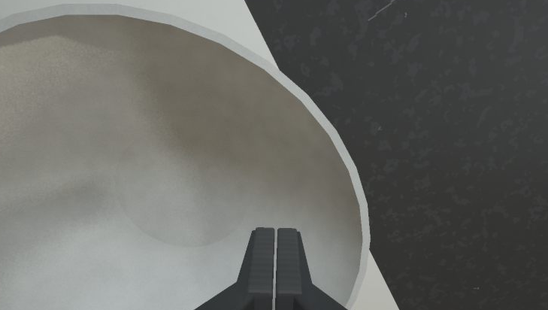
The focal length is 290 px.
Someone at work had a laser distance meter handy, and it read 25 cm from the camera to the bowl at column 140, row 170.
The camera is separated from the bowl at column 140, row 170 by 25 cm.
